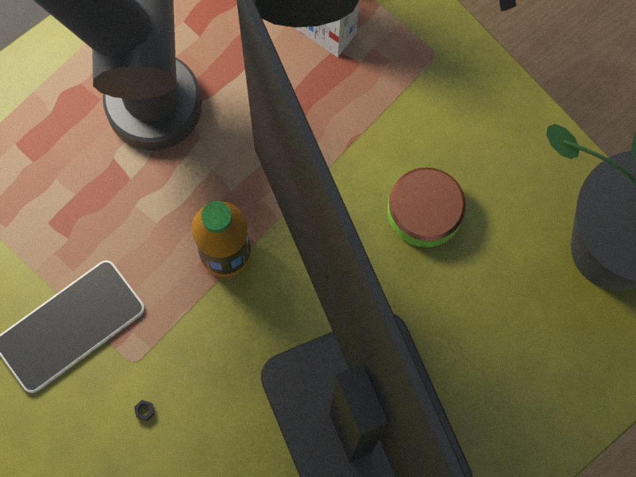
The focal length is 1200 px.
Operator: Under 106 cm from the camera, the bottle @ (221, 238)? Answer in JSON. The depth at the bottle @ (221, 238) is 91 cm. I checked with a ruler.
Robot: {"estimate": true}
